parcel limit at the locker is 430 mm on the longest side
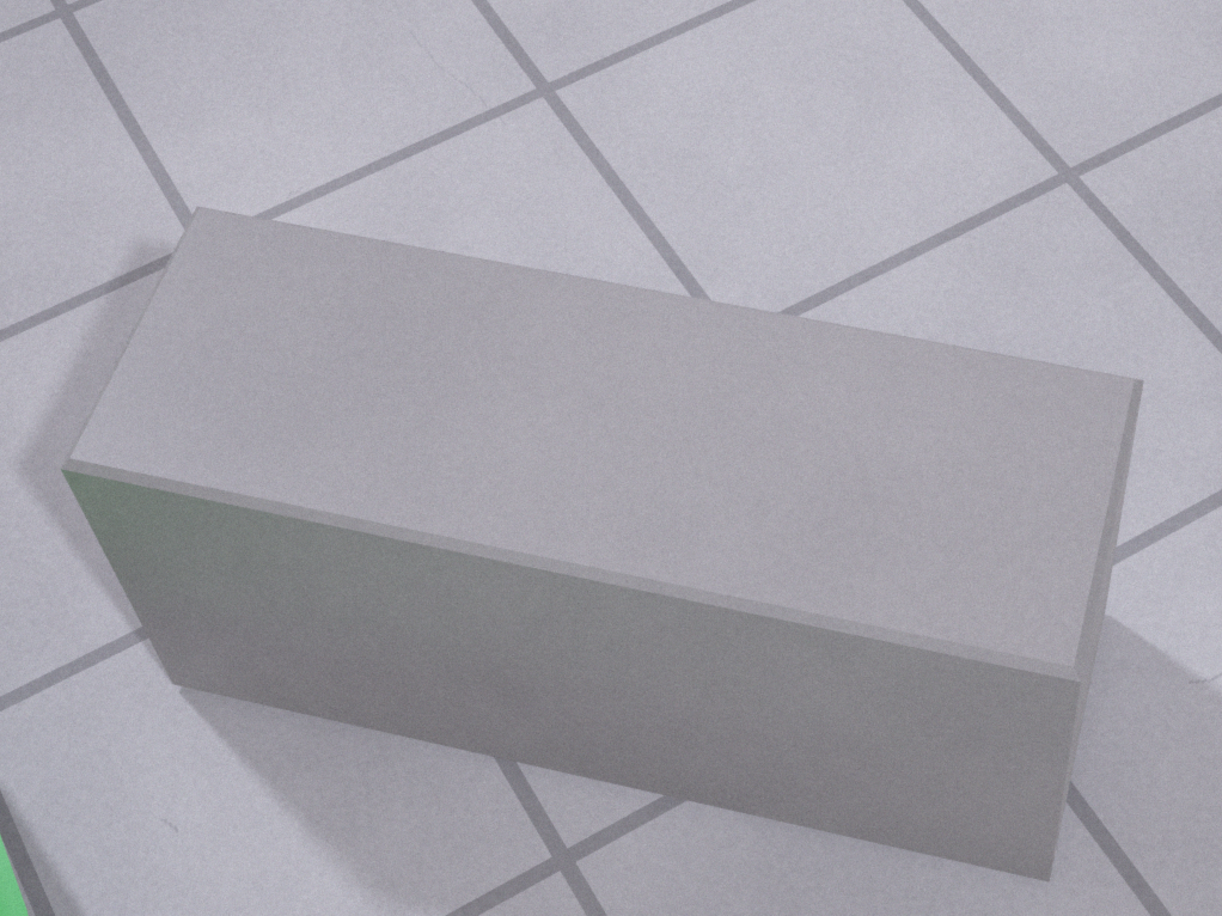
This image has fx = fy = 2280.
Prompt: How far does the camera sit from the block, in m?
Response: 0.203

